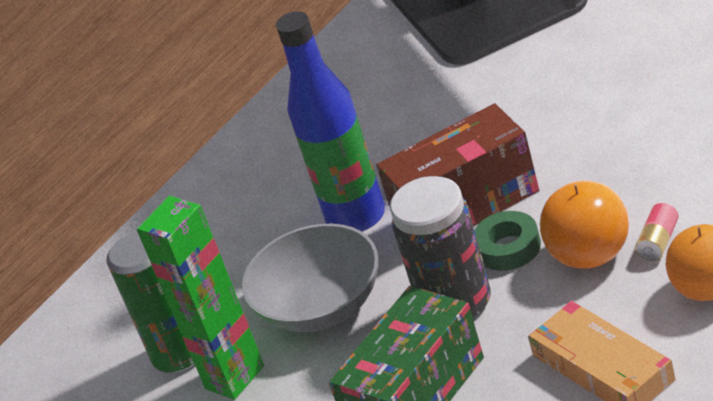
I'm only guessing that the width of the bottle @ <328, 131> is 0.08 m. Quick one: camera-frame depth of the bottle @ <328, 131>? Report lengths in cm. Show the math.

Actual span: about 5.8 cm
Opposite edges: (295, 132), (355, 112)
Span in the image = sqrt((355 - 295)^2 + (132 - 112)^2) = 63 px
Focal length: about 2020 px
Depth = focal length * actual span / span in the image = 2020 * 5.8 / 63 = 186.0 cm
